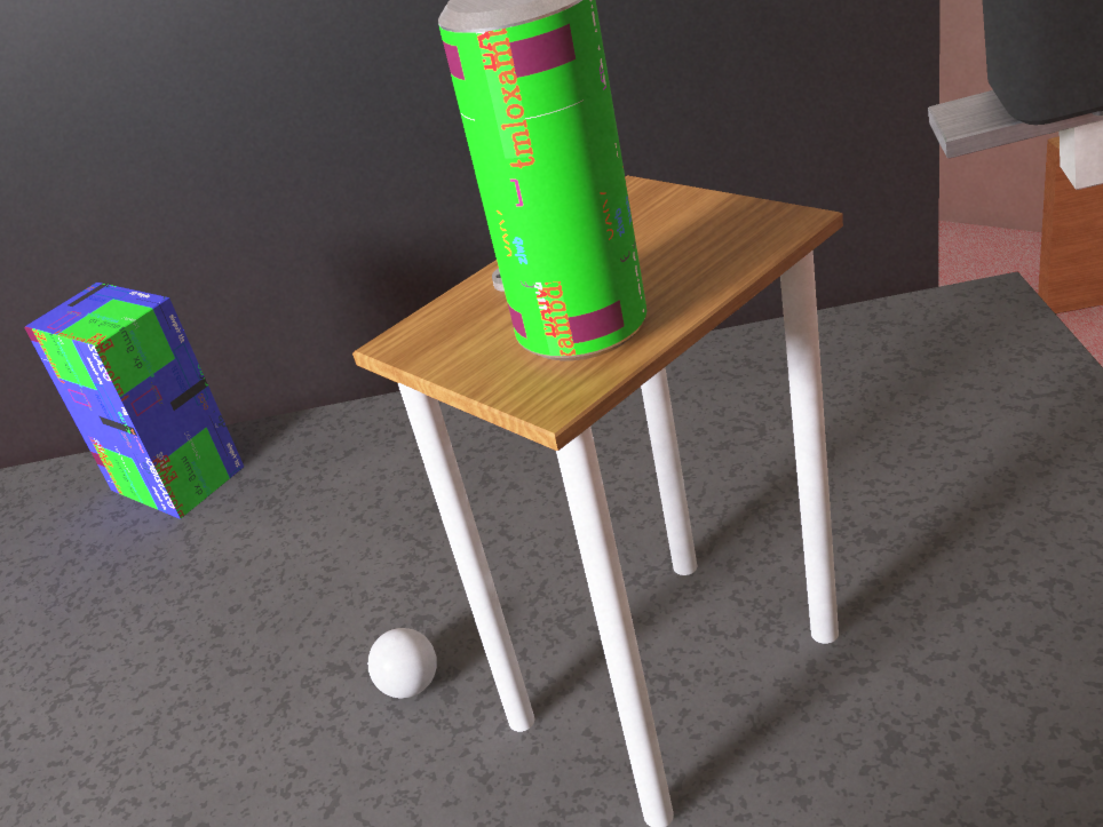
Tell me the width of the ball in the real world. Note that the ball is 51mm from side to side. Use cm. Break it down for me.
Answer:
Physical span ≈ 5.1 cm (your figure)
There's nothing to calculate: the width is 5.1 cm.
